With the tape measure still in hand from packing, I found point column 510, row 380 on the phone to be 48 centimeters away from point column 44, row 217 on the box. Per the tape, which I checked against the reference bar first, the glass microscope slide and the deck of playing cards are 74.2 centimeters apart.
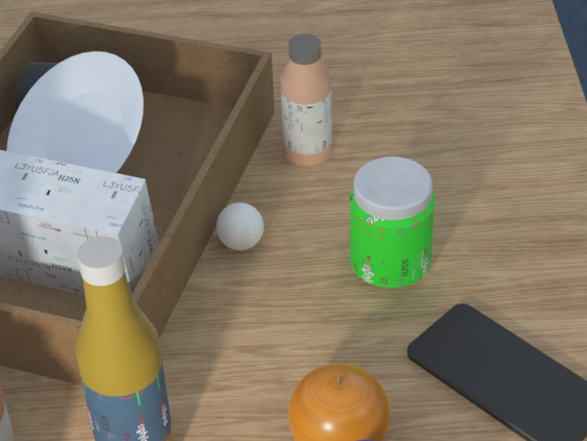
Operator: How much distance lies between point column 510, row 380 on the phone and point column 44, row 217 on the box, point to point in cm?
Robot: 48 centimeters
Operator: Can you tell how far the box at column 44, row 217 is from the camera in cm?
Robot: 129.6 centimeters
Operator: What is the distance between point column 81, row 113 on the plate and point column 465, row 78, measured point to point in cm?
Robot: 47.6 centimeters
